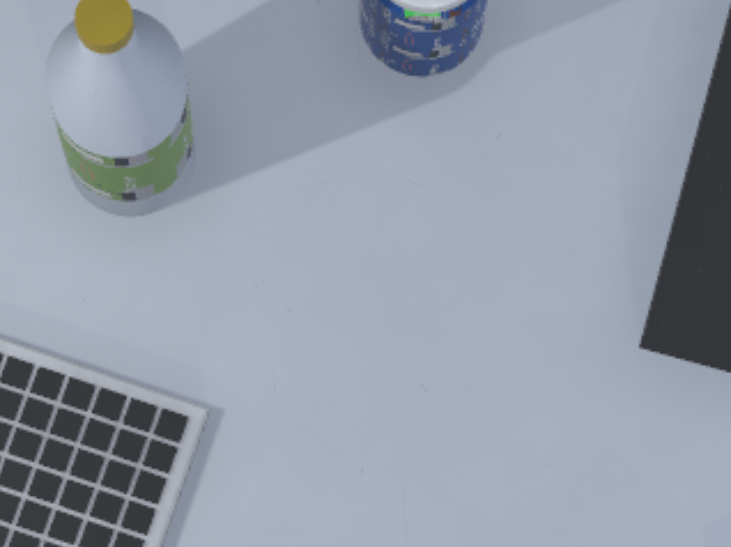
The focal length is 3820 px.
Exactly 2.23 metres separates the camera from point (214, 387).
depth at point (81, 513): 2.2 metres.
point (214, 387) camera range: 2.23 metres.
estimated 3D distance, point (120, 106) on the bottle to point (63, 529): 0.28 metres.
